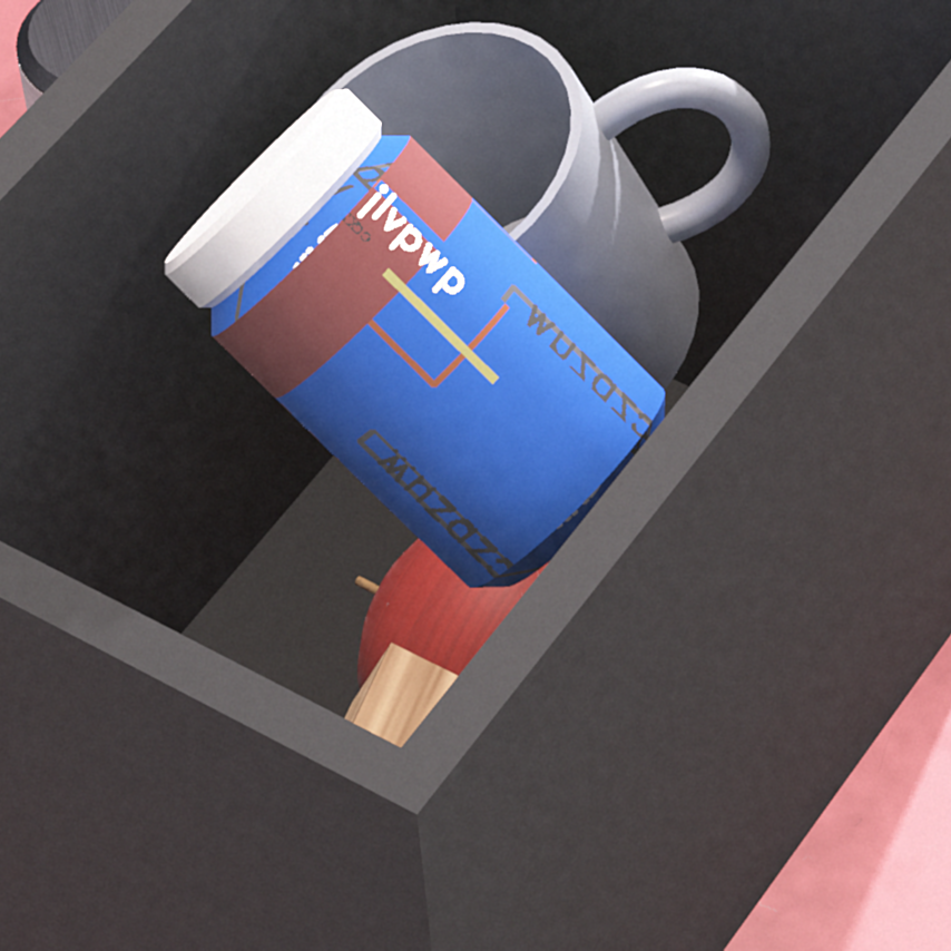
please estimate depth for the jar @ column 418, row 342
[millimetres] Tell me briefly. Approximately 968mm.
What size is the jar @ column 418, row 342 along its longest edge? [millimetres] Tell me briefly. Around 114mm, longest side.
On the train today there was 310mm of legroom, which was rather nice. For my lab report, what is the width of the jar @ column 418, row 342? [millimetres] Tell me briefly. About 66mm.
